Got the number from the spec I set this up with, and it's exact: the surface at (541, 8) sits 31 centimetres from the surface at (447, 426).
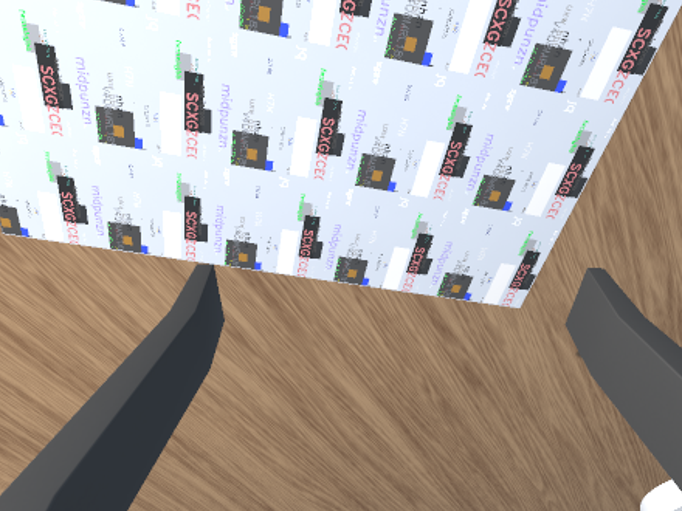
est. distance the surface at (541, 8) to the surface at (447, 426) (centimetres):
31
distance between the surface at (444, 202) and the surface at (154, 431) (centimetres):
20
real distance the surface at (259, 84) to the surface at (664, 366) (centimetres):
20
